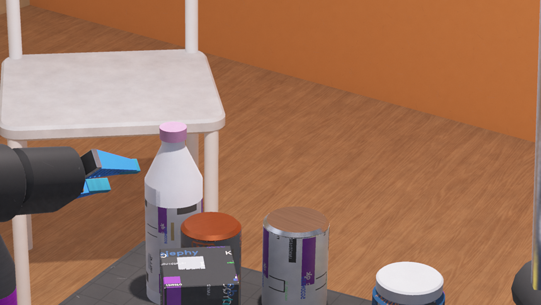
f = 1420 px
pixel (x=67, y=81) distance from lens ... 2.9 metres
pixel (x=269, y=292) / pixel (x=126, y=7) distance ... 3.1 metres
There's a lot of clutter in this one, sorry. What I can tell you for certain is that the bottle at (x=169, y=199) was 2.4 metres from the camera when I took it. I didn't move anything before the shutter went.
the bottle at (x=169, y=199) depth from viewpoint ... 2.4 metres
